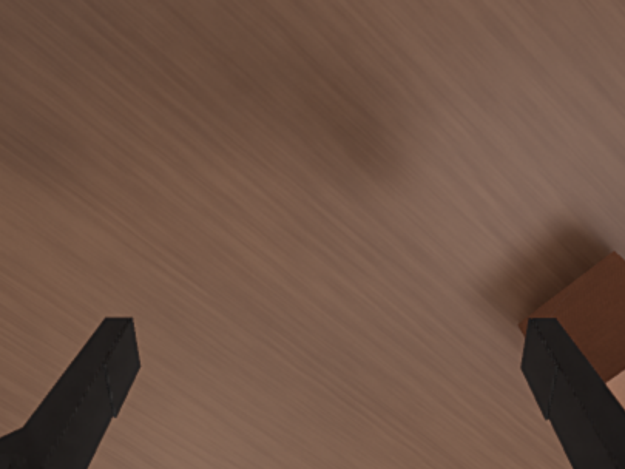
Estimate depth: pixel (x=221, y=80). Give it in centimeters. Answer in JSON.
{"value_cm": 15}
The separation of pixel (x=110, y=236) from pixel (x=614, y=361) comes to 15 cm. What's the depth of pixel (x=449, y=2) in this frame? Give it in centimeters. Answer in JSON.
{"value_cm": 14}
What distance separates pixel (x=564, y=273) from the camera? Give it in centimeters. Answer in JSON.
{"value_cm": 17.6}
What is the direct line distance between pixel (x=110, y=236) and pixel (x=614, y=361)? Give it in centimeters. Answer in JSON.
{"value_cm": 15}
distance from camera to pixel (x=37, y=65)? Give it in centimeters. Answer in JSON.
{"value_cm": 14.9}
